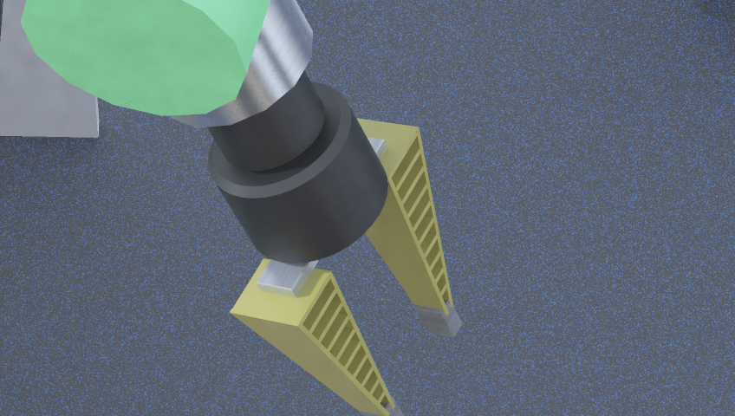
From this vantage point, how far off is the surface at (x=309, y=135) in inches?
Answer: Depth: 44.1 inches.
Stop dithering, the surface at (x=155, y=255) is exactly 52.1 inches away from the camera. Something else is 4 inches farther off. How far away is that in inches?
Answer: That comes to 56.1 inches.
